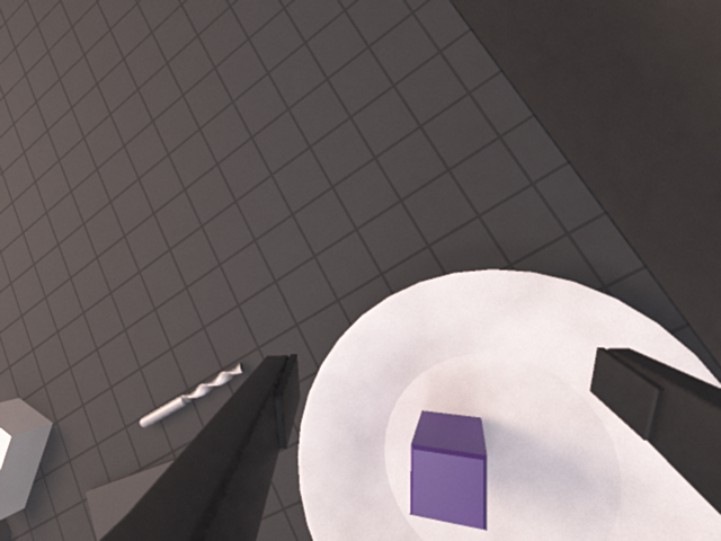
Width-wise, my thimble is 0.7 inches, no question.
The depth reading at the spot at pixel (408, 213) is 7.8 inches.
